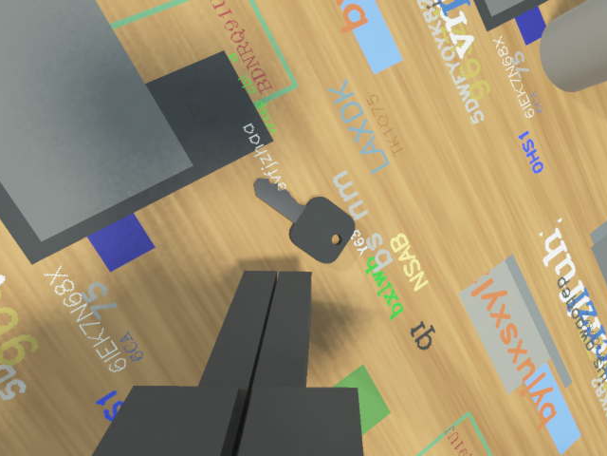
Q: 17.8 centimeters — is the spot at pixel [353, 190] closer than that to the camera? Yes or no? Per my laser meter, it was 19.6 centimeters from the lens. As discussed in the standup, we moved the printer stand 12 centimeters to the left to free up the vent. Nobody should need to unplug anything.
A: No.
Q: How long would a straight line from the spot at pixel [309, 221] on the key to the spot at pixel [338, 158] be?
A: It comes to 3.4 centimeters.
